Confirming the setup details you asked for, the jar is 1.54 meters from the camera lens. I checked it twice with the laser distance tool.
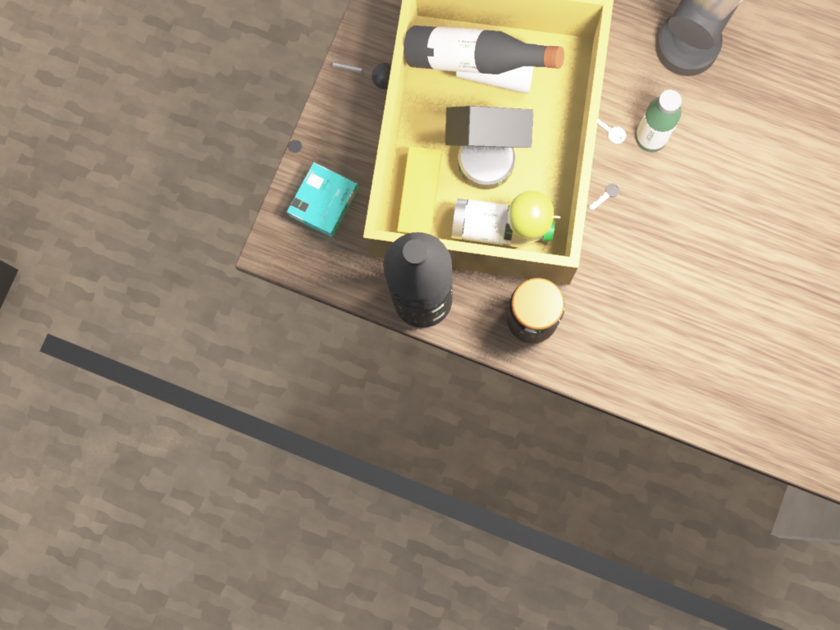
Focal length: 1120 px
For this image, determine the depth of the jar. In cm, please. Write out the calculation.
Depth = 154.0 cm (given)
No estimate is needed, so the answer is 154.0 cm.
